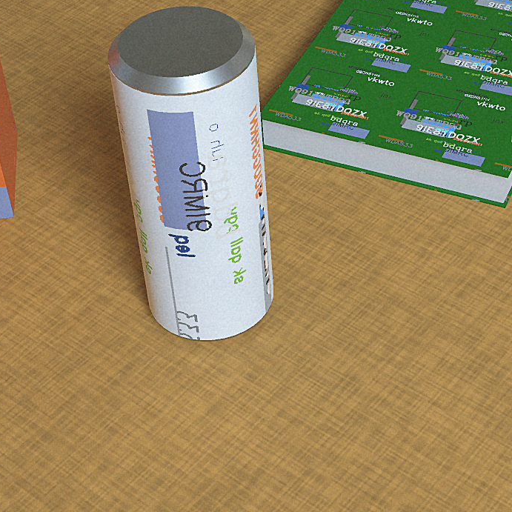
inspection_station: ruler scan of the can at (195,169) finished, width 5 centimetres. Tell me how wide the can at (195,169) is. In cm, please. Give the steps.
Physical span ≈ 5.0 cm (from the question)
So the width is 5.0 cm.
